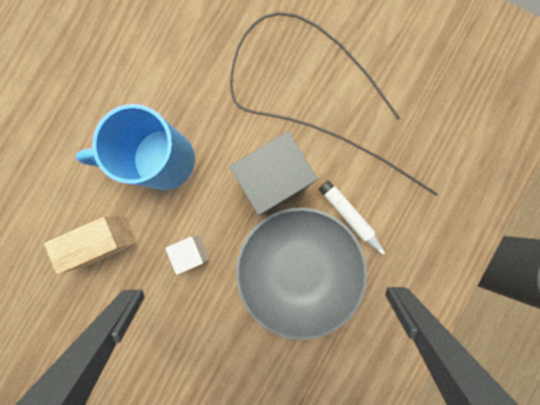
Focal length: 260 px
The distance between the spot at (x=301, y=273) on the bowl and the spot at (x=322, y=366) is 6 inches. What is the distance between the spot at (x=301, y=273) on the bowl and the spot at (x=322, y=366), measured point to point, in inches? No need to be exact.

According to the information above, 6 inches.

